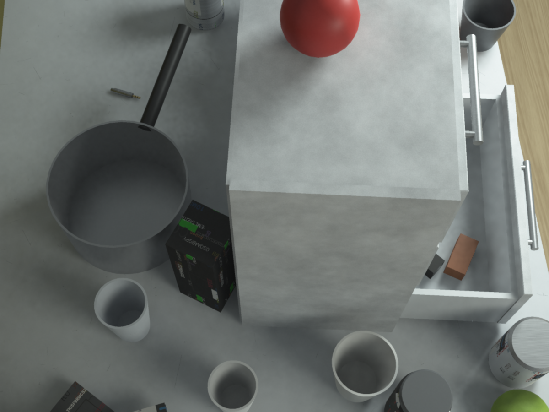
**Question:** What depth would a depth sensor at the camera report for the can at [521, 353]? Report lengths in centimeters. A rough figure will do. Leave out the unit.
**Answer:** 104

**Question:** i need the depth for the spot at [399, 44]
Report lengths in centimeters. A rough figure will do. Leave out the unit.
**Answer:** 82

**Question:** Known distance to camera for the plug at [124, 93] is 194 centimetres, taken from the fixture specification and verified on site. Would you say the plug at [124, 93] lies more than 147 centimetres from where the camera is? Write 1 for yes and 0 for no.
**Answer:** 1

